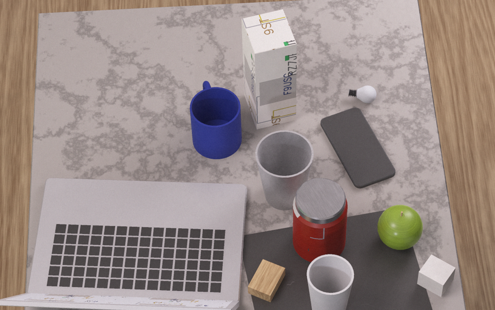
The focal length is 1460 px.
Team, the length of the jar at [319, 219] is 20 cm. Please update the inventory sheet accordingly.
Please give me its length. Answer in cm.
20
